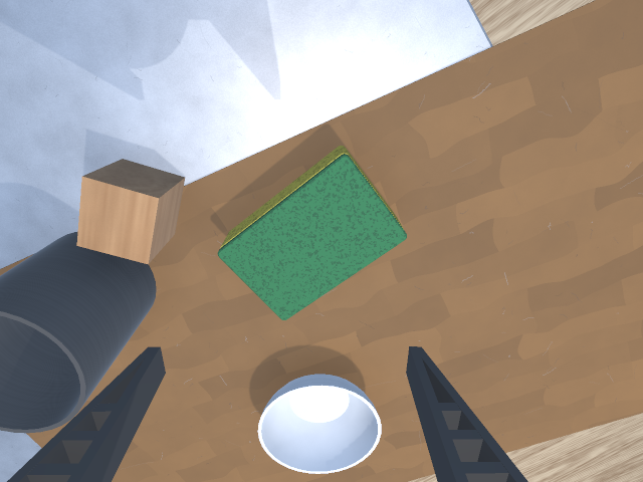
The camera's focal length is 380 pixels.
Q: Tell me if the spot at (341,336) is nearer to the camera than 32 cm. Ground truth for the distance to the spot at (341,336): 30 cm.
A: Yes.
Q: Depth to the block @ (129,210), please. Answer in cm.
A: It's 21 cm away.
